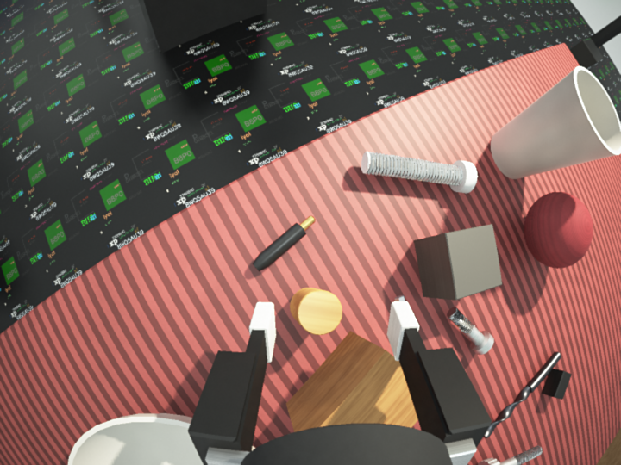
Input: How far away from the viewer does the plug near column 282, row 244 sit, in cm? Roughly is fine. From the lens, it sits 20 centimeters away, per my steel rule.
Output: Using the given value, 20 centimeters.
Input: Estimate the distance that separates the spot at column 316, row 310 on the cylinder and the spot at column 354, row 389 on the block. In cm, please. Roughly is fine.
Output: 5 centimeters
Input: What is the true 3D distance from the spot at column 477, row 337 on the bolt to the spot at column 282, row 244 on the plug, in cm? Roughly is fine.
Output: I get 17 centimeters.
